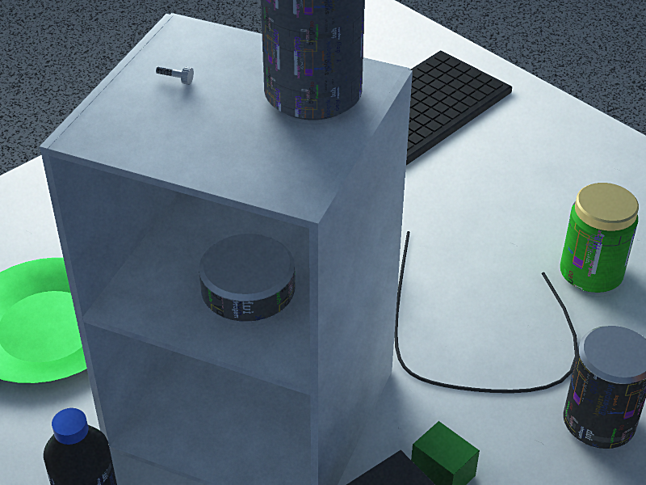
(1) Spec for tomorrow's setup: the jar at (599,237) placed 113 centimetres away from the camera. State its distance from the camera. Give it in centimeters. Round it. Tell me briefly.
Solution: The camera sees the jar at (599,237) at a depth of 123 centimetres.
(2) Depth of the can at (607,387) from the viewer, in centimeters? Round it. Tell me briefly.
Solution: Relative to the camera, the can at (607,387) sits at a depth of 107 centimetres.
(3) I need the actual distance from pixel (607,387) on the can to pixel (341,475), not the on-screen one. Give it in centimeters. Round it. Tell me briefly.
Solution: The 3D distance between pixel (607,387) on the can and pixel (341,475) comes to 27 centimetres.
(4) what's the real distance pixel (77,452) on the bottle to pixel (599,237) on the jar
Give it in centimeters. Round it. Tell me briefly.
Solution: From pixel (77,452) on the bottle to pixel (599,237) on the jar it is 60 centimetres.
